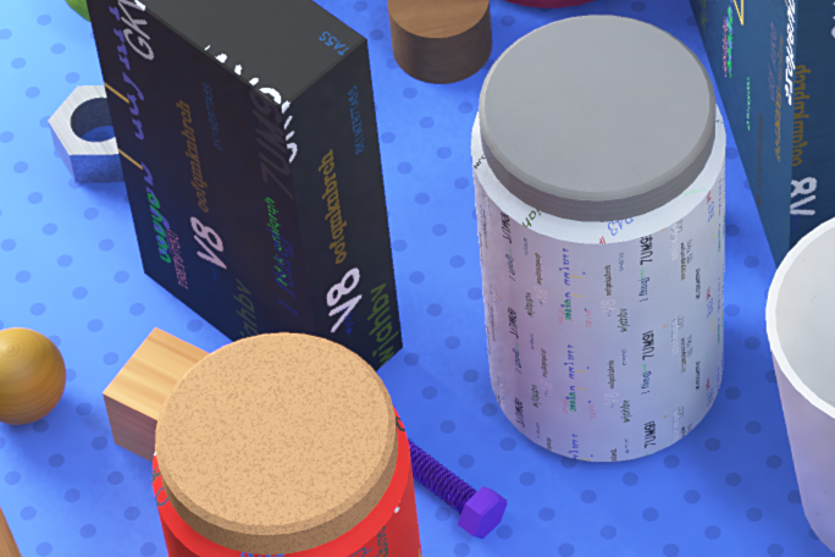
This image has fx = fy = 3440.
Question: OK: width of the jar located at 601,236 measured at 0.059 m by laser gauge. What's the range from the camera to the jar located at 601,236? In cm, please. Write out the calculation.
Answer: True size ≈ 5.9 cm (given)
Edge pixels: (479, 238), (724, 238)
Size in the image = 724 − 479 = 245 px
Depth = focal length × true size / size in the image = 3440 × 5.9 / 245 = 82.8 cm
